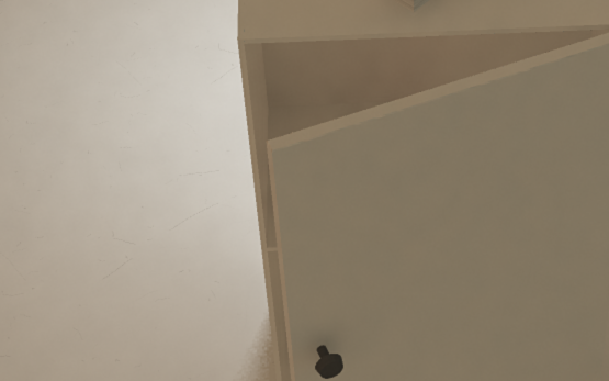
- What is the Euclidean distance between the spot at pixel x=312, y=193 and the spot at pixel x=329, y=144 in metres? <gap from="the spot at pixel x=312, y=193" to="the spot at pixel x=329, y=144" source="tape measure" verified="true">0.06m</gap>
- 0.06m
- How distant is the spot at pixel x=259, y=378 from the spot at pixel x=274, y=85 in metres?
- 0.37m
